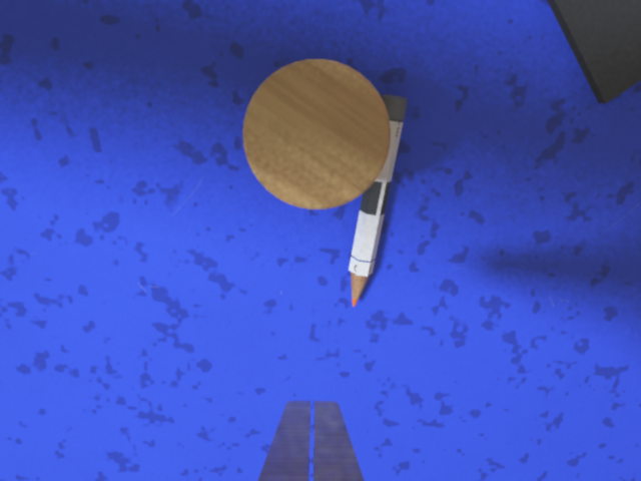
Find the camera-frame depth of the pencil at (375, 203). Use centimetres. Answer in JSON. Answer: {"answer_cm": 17.8}
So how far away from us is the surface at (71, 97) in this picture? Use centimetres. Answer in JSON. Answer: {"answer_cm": 17.3}
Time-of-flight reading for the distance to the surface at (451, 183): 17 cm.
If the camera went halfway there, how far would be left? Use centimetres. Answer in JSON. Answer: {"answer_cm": 8.5}
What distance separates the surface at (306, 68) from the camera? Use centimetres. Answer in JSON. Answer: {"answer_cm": 11.2}
